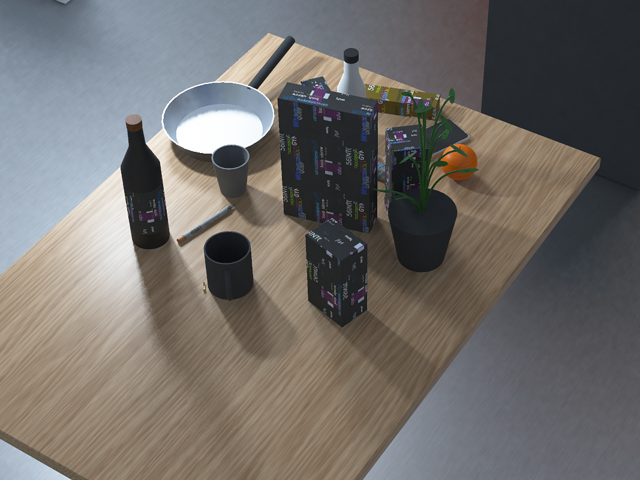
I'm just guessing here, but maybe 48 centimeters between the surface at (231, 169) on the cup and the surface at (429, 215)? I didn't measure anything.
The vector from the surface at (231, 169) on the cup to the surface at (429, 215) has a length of 42 centimeters.
